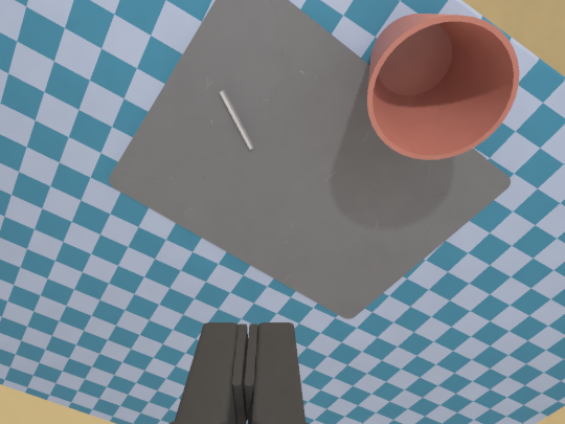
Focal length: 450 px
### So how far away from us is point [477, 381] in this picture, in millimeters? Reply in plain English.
Maybe 515 mm.

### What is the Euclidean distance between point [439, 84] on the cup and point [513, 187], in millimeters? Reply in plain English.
~120 mm

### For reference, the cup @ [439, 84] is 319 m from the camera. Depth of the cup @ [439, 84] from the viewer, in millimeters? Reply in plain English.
It looks closer to 319 mm, so I'd double-check that 319 m.

